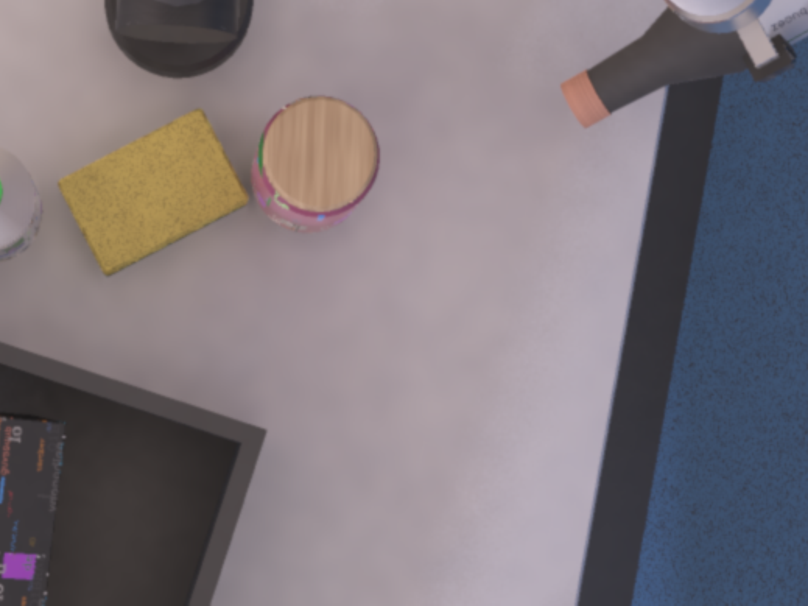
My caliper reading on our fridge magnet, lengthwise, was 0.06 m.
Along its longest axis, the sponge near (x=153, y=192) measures 0.1 m.
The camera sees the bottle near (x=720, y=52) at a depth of 1.6 m.
